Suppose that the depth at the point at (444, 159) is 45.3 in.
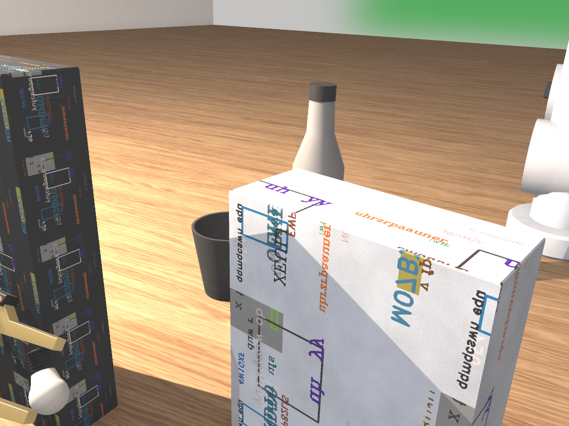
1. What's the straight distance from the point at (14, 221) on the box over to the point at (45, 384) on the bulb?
Around 4 in
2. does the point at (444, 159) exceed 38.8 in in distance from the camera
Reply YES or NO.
YES
